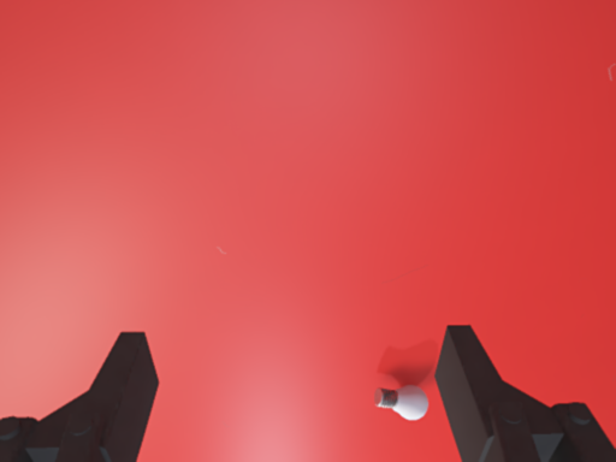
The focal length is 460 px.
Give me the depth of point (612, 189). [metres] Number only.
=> 0.222
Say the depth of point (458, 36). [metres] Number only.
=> 0.172
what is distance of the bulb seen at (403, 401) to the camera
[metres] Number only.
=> 0.298
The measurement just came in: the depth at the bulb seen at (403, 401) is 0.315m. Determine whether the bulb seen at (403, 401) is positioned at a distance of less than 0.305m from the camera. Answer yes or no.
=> No.
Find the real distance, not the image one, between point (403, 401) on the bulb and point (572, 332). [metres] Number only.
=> 0.123
